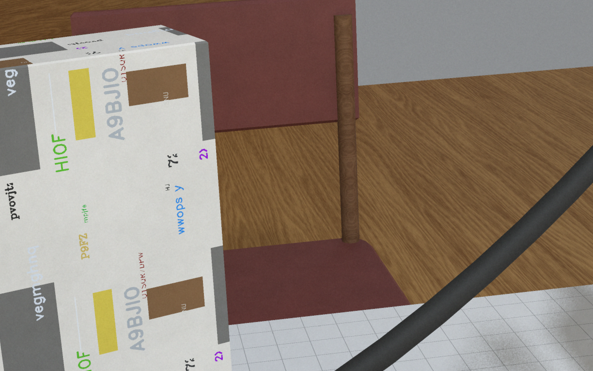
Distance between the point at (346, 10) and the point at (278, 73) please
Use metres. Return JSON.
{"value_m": 0.138}

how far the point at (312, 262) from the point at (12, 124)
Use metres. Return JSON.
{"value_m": 1.291}

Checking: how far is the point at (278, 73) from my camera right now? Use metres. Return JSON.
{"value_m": 1.708}

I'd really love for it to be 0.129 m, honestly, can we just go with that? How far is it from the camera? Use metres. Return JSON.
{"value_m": 1.708}

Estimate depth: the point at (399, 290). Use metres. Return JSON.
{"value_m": 1.602}

